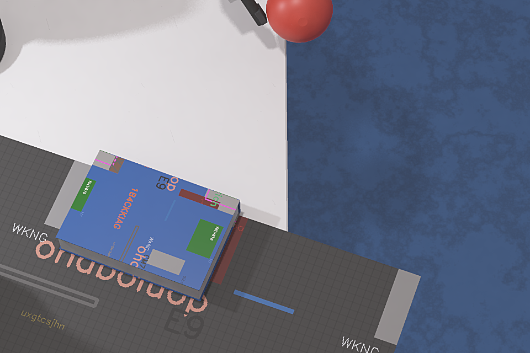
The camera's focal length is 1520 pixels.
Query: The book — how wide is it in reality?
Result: 0.12 m
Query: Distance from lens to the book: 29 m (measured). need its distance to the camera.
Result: About 1.71 m, going by the photo. Is 29 m a typo?
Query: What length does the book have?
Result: 0.18 m
